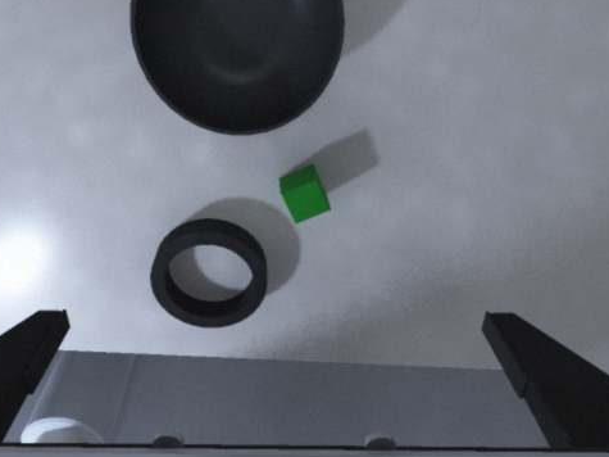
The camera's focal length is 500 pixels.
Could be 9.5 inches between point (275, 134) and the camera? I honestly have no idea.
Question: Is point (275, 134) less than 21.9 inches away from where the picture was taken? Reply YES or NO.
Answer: YES

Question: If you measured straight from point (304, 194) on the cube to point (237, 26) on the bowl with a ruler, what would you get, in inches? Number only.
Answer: 5

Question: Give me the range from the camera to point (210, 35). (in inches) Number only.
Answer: 13.7

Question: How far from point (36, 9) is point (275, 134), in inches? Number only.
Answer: 7.3

